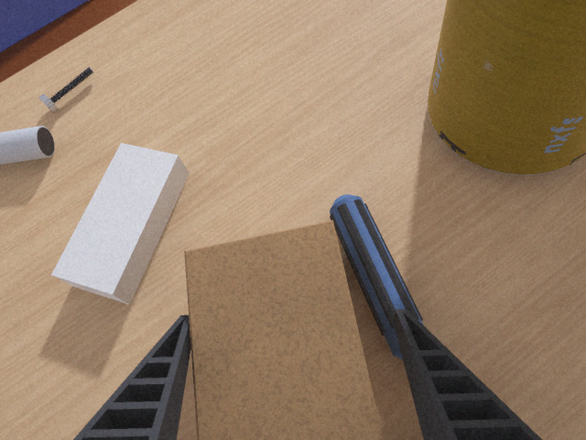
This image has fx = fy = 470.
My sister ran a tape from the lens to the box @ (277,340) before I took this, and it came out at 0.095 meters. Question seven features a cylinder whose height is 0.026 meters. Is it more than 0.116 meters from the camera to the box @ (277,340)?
No.

